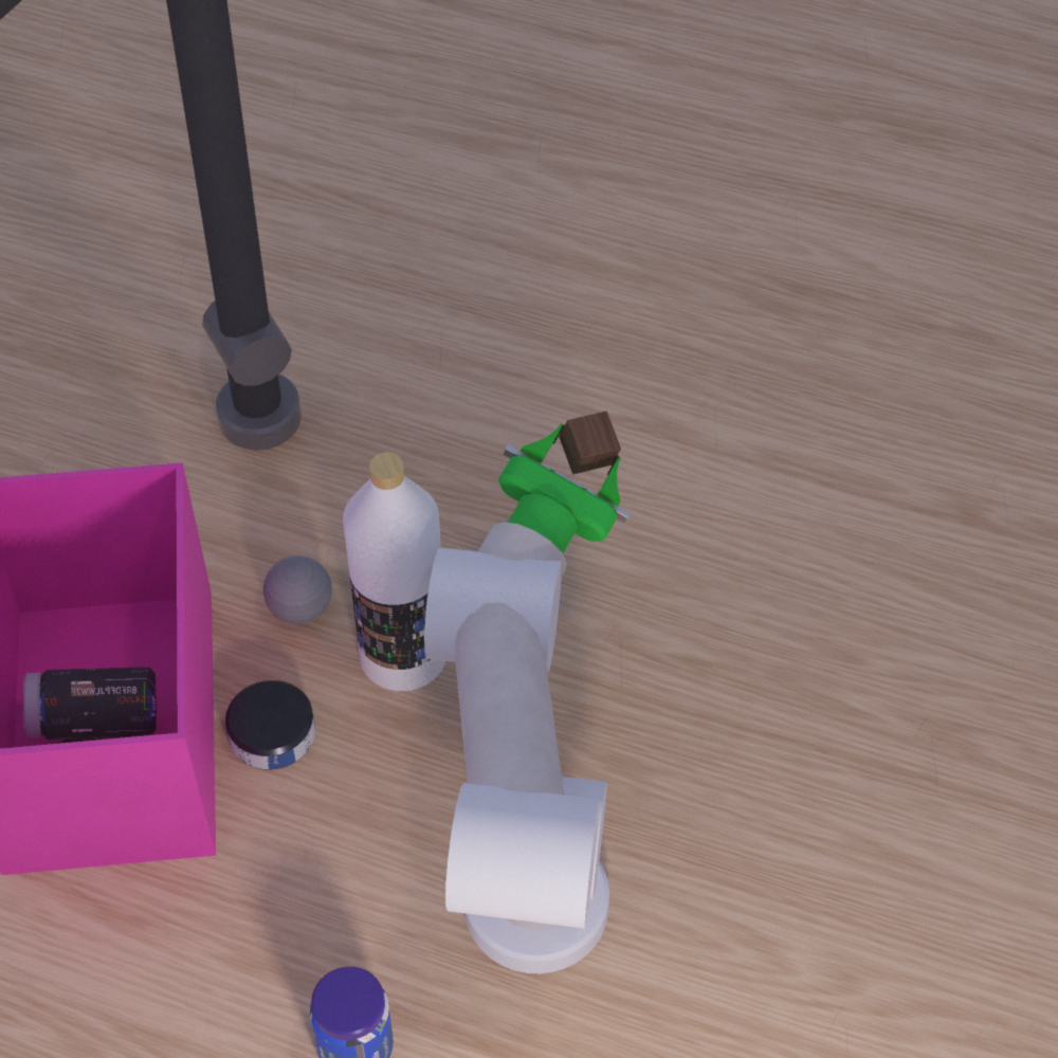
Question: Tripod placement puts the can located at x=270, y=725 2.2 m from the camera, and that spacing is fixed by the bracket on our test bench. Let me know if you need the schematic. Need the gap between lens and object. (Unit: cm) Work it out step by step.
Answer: Distance from the camera ≈ 220.0 cm (from the question)
Answer: 220.0 cm
